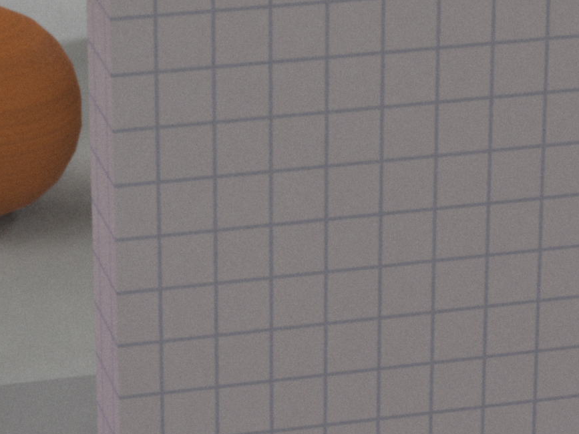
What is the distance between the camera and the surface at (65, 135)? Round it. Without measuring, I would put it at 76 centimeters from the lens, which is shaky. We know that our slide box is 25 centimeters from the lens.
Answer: 103 centimeters.
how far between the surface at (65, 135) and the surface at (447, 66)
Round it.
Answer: 53 centimeters.
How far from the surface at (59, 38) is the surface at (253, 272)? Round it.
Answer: 74 centimeters.
